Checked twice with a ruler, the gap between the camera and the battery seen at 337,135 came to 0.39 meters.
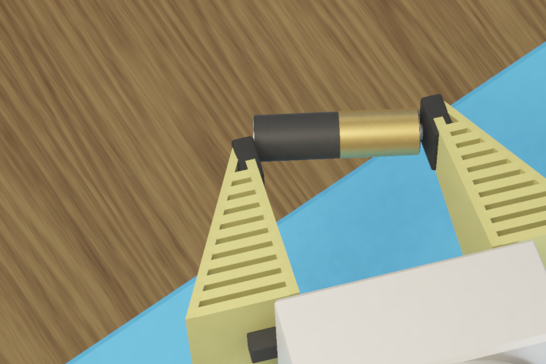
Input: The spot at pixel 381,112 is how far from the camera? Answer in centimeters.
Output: 39.3 centimeters.
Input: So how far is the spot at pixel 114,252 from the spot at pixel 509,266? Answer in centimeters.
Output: 84.6 centimeters.
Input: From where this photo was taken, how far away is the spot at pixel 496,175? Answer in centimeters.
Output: 37.4 centimeters.
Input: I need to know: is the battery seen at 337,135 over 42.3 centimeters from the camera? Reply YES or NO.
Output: NO.
